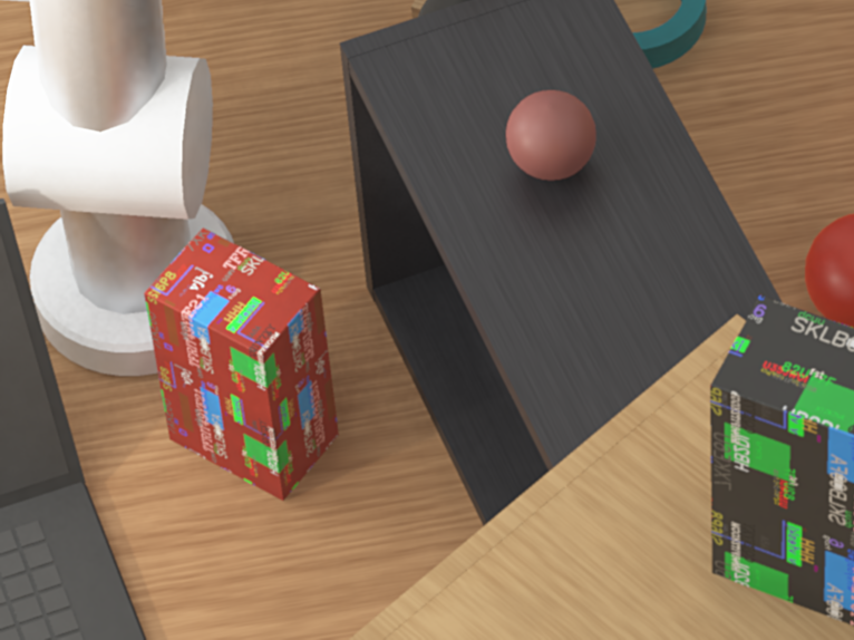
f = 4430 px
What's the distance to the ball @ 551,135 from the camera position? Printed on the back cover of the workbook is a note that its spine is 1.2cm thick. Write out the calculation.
Real span: about 5.6 cm
Endpoints: (519, 103), (582, 166)
Apparent span = sqrt((582 - 519)^2 + (166 - 103)^2) = 89 px
Depth = focal length * real span / apparent span = 4430 * 5.6 / 89 = 278.7 cm
